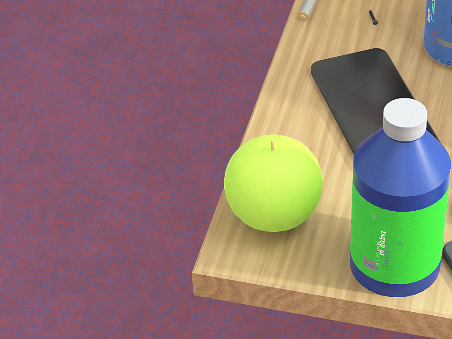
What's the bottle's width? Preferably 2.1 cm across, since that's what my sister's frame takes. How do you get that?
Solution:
Distance ≈ 100.6 cm
Edges: (352, 195), (447, 199)
Size in pixels = √((447 − 352)² + (199 − 195)²) = 95 px
Focal length ≈ 1410 px
True size = distance × size in pixels ÷ focal length = 100.6 × 95 ÷ 1410 = 6.8 cm
